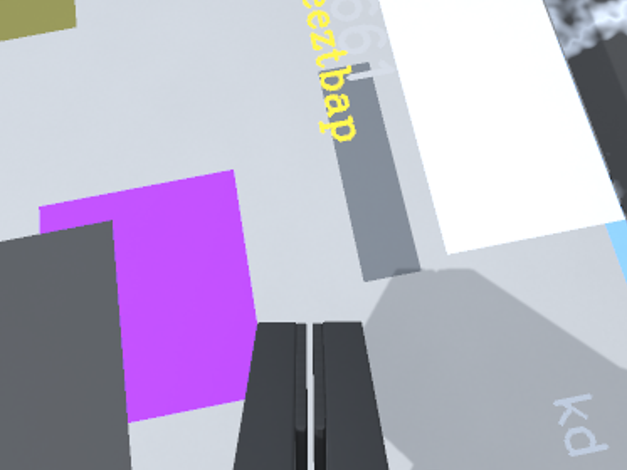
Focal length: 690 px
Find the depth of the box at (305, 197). 140 millimeters
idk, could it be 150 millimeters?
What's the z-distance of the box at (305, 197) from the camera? 140 millimeters
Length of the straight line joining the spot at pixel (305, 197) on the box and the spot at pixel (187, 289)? 29 millimeters
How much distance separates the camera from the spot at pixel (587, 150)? 140 millimeters
